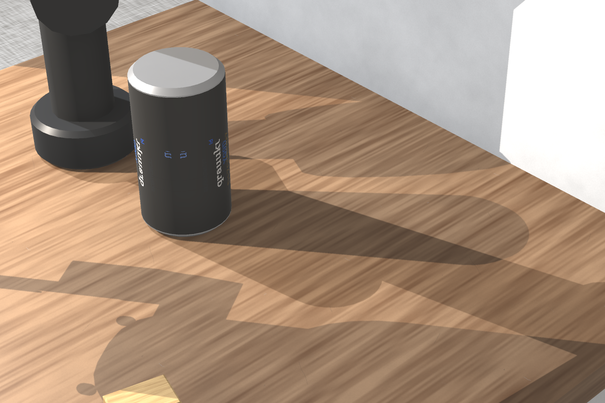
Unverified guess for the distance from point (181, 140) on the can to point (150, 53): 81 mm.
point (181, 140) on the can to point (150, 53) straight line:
69 mm
